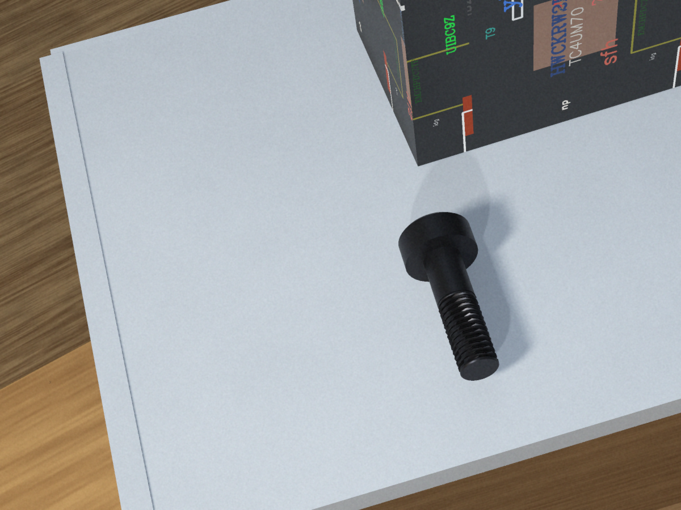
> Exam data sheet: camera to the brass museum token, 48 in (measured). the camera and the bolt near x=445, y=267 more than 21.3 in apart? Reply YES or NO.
NO
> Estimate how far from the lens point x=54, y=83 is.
18.6 in
